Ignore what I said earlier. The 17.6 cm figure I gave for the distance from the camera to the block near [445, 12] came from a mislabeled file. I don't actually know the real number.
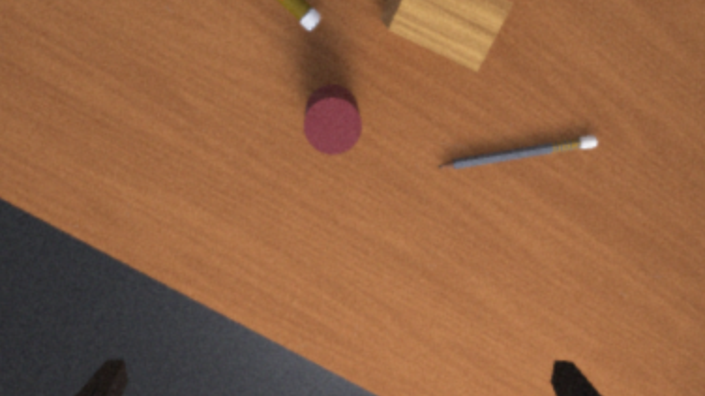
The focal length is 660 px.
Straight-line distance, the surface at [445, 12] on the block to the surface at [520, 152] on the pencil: 13.1 cm.
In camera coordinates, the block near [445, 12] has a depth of 36.8 cm.
